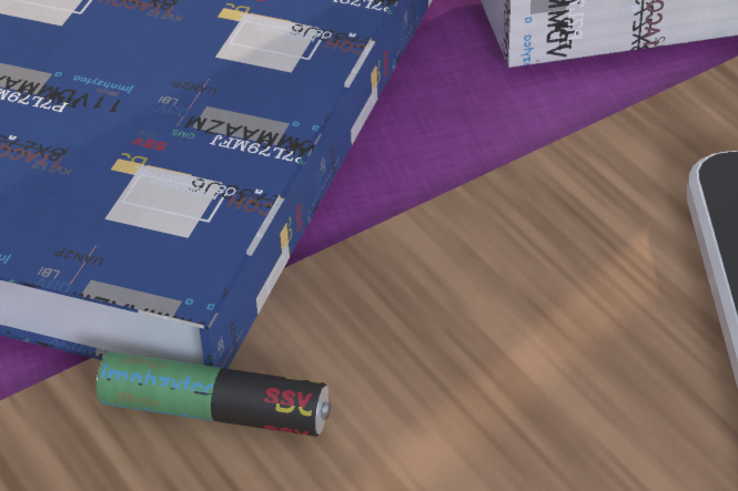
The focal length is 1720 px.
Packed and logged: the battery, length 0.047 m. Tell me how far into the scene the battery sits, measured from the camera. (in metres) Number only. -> 0.339
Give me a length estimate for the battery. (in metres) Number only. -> 0.047
